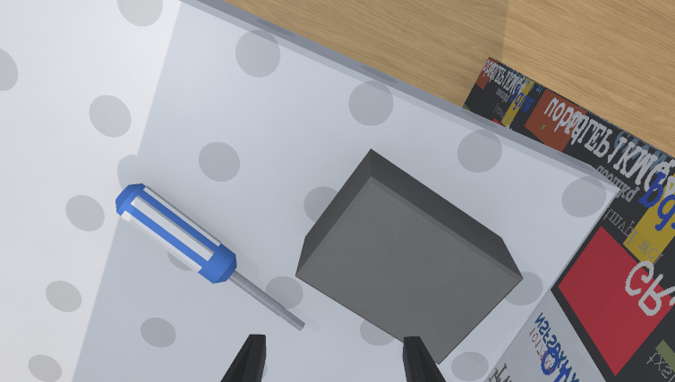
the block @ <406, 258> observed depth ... 0.155 m
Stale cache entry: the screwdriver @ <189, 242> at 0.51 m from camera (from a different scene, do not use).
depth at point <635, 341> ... 0.265 m
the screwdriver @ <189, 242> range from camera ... 0.177 m
